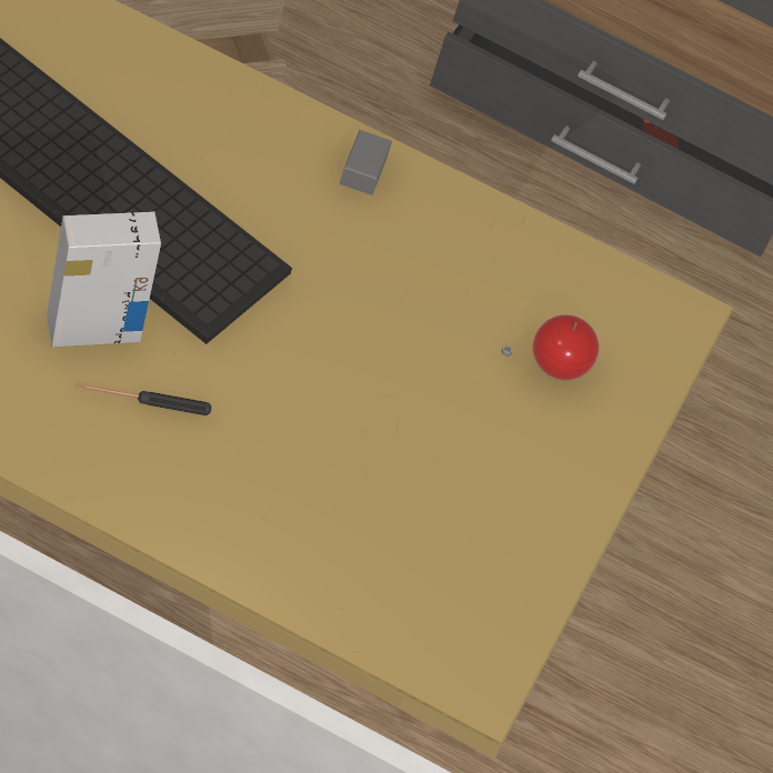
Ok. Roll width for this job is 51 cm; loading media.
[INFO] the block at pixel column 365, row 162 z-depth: 289 cm.
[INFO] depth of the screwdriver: 269 cm.
